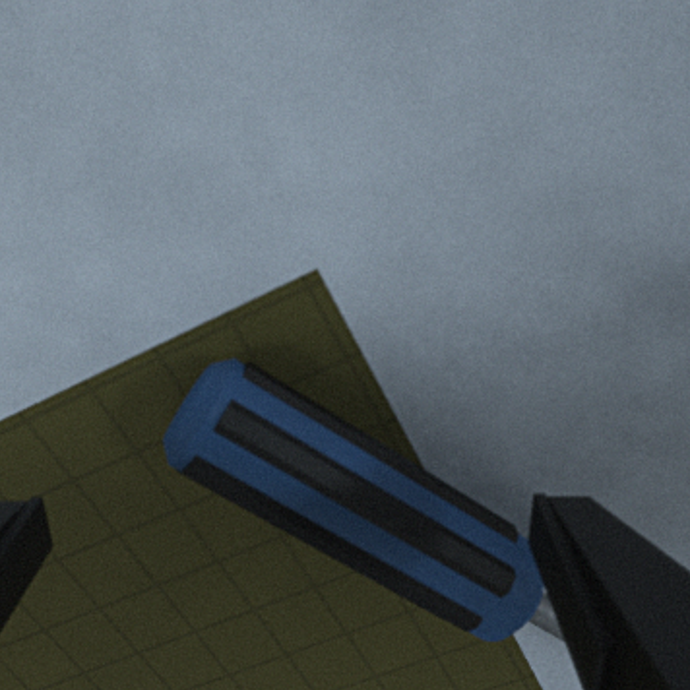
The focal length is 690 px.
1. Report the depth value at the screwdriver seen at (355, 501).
118 mm.
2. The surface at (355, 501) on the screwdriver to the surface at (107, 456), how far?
56 mm.
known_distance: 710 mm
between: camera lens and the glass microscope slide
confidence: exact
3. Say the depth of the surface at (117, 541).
150 mm.
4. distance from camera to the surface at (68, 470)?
143 mm.
